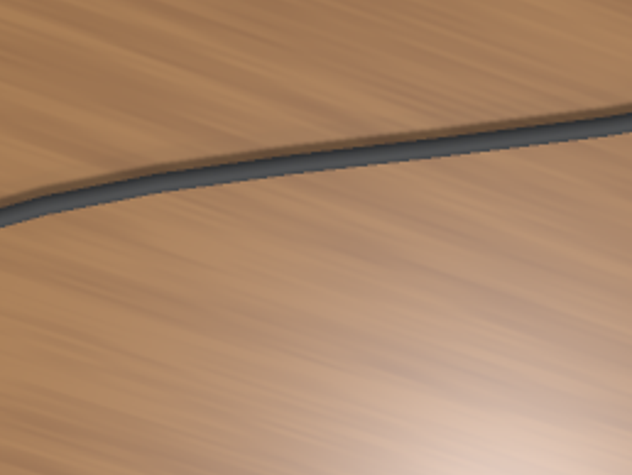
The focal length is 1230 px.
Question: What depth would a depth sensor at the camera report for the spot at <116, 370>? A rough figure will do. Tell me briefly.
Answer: About 11 inches.

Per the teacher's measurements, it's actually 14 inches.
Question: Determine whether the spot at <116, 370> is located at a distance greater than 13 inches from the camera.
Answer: Yes

